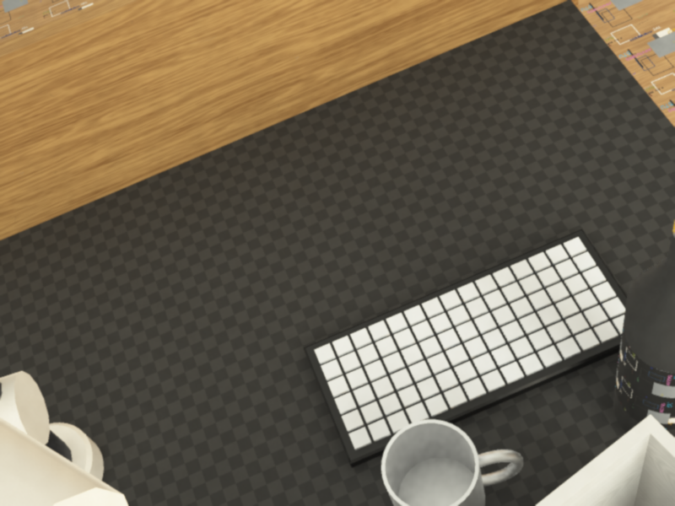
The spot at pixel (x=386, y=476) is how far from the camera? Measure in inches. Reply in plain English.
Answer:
It's about 30.8 in away.
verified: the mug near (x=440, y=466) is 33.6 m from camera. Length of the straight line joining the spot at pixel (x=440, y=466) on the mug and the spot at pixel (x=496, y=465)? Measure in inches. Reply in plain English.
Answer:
About 1.9 in.
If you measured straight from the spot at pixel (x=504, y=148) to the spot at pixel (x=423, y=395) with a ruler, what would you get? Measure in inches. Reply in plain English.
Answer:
Roughly 12.1 in in a straight line.
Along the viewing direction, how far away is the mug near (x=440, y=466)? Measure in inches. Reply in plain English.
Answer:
About 33.6 in, going by the photo. Is 33.6 m a typo?
